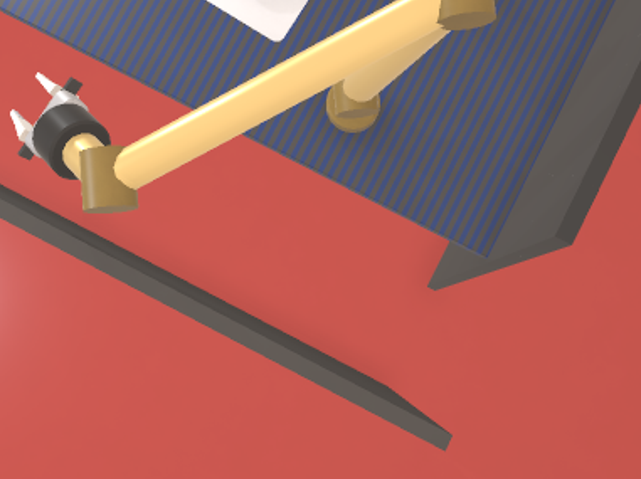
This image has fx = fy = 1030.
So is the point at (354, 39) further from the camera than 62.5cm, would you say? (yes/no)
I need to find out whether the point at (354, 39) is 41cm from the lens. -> Yes
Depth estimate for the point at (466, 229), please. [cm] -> About 149.8cm
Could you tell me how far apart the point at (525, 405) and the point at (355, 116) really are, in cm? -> About 105.4cm
